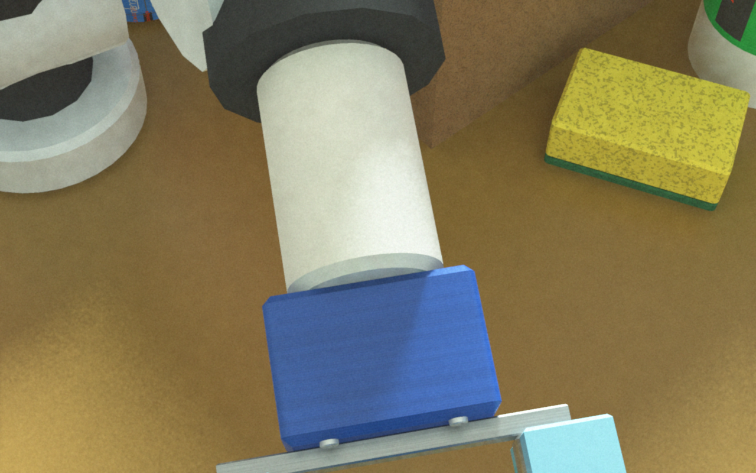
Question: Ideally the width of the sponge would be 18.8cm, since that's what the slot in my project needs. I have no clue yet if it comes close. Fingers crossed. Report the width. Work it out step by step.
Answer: Depth ~ 61.5 cm
Edge pixels: (558, 105), (735, 153)
Apparent span = sqrt((735 - 558)**2 + (153 - 105)**2) = 183 px
Focal length ~ 1130 px
True span = depth * apparent span / focal length = 61.5 * 183 / 1130 = 10.0 cm
